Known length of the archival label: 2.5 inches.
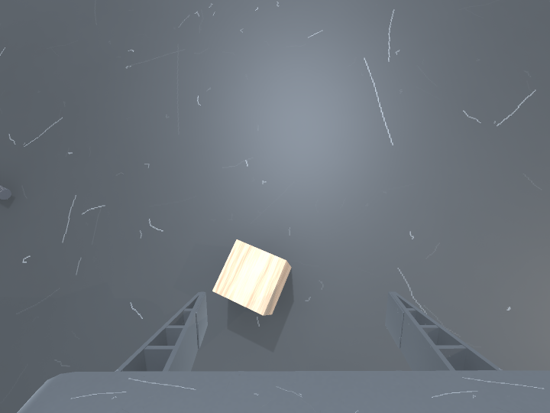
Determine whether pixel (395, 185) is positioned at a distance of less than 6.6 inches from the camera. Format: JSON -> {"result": false}
